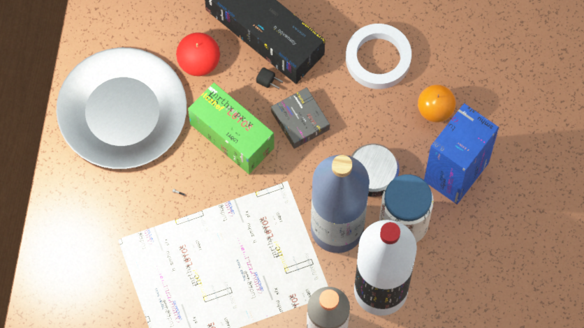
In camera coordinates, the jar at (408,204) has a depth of 3.11 metres.
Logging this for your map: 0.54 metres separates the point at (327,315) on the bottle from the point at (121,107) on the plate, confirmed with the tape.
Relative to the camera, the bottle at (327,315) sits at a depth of 3.06 metres.
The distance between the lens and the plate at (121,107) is 3.31 metres.
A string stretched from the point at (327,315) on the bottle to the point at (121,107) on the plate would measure 0.54 metres.
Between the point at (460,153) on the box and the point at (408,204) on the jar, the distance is 0.12 metres.
